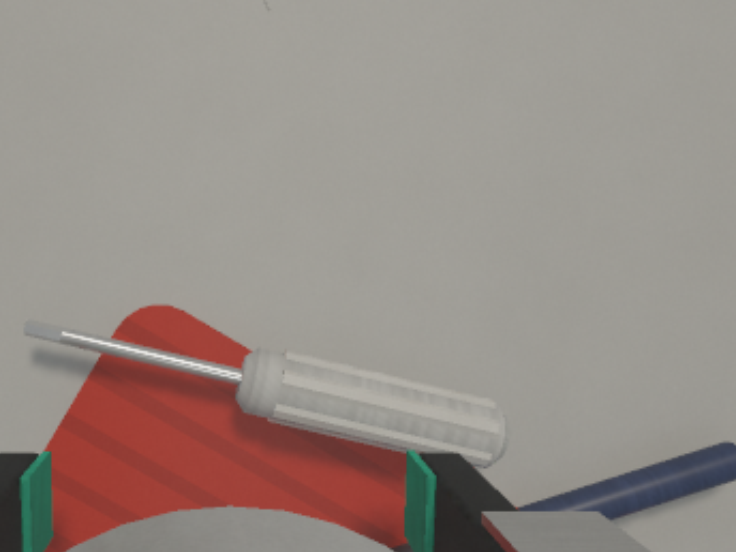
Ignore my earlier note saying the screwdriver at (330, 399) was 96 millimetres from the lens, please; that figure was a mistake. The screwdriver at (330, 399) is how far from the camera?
~172 millimetres
